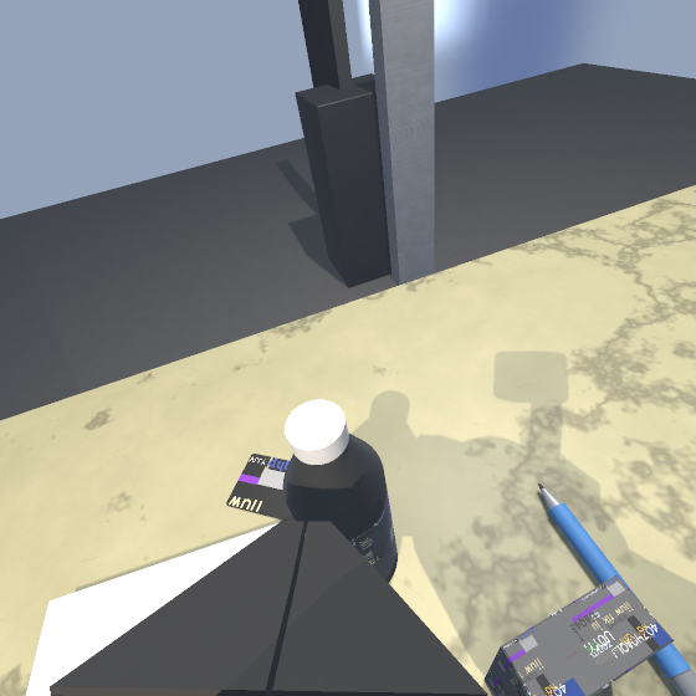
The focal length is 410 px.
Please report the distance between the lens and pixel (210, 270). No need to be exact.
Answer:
around 255 centimetres
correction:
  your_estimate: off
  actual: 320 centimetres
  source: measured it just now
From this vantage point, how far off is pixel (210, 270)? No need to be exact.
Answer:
320 centimetres
